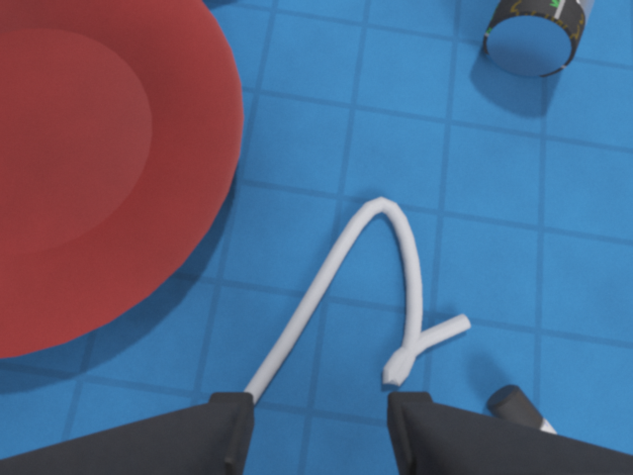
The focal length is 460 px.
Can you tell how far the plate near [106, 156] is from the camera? approx. 6.5 in
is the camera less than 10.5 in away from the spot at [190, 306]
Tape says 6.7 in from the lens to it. yes
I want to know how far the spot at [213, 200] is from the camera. approx. 6.4 in
